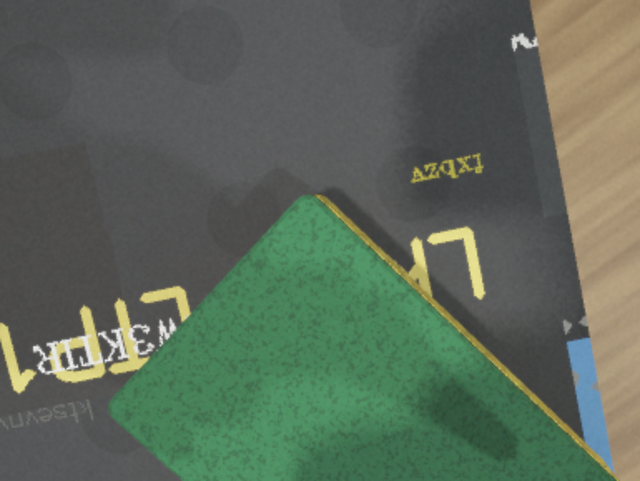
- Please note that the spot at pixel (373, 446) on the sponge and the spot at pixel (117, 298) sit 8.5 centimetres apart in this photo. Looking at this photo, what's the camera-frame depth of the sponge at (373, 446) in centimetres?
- 18 centimetres.
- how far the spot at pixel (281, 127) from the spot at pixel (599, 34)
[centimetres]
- 9 centimetres.
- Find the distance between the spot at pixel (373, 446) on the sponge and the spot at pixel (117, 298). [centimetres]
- 8.5 centimetres.
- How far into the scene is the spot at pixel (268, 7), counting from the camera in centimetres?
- 20.6 centimetres.
